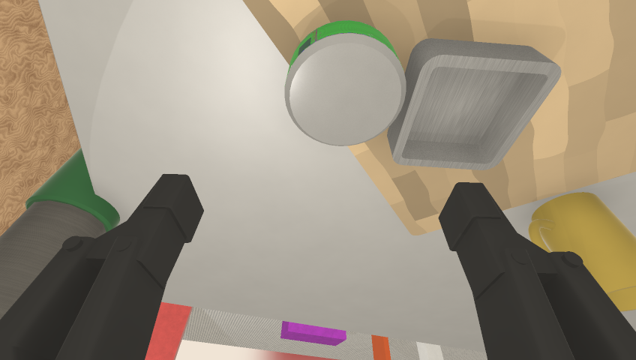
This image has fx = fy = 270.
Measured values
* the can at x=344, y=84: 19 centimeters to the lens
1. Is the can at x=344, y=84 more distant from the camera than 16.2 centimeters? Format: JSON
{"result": true}
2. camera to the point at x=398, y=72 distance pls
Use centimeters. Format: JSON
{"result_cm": 18.4}
